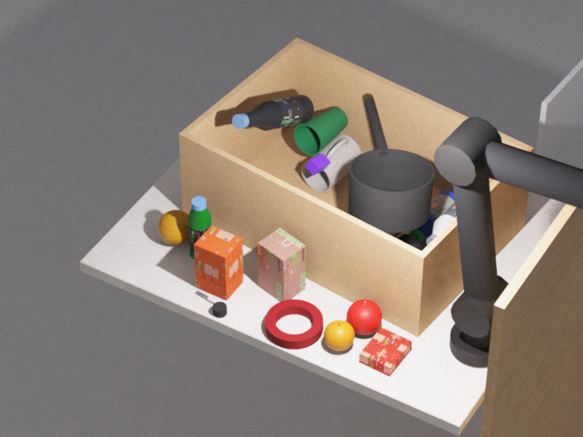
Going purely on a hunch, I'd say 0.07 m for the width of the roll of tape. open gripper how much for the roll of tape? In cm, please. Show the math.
Depth ≈ 374.3 cm
Edge pixels: (265, 324), (322, 324)
Size in the image = 322 - 265 = 57 px
Focal length ≈ 1900 px
Physical size = depth · size in the image / focal length = 374.3 · 57 / 1900 = 11.2 cm
